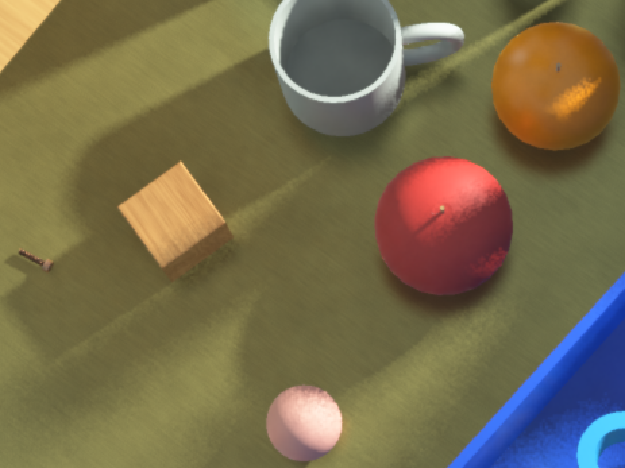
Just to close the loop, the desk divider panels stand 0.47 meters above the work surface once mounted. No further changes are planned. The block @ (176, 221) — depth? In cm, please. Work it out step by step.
Real size ≈ 4.4 cm
Endpoints: (145, 244), (207, 199)
Size in the image = √((207 - 145)² + (244 - 199)²) = 77 px
Focal length ≈ 2160 px
Distance from the camera = focal length × real size / size in the image = 2160 × 4.4 / 77 = 123.4 cm
